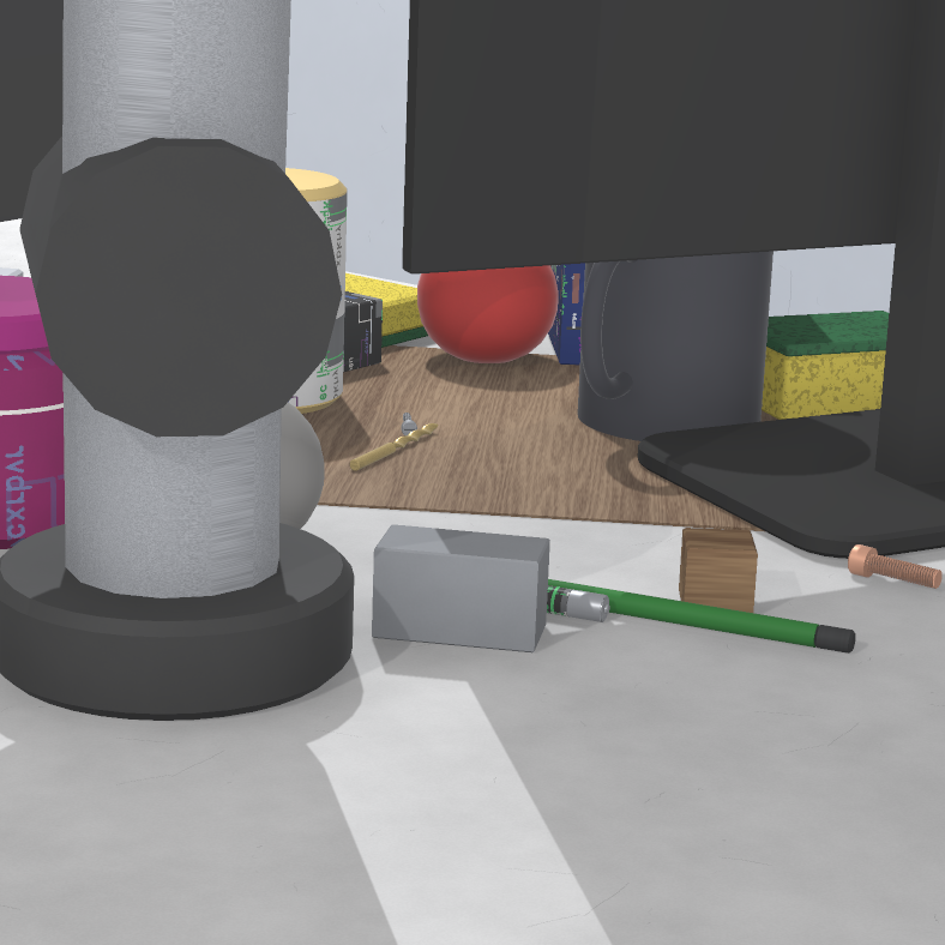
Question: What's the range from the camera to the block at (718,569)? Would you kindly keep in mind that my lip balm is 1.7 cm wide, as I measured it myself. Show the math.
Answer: Actual size: about 2.9 cm
Edge pixels: (680, 566), (755, 571)
Size in the image = sqrt((755 - 680)^2 + (571 - 566)^2) = 75 px
Focal length: about 2330 px
Distance from the camera = focal length * actual size / size in the image = 2330 * 2.9 / 75 = 90.1 cm
